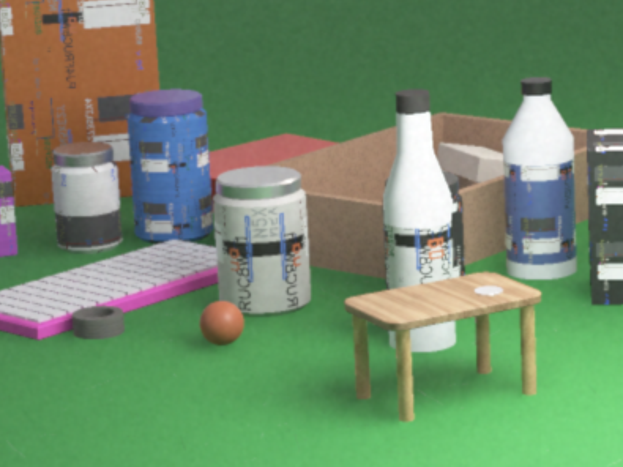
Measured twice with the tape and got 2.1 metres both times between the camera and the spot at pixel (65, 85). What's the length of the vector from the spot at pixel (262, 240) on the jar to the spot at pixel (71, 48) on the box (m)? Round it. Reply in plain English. Straight line: 0.4 metres.
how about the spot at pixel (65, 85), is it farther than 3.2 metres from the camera No.
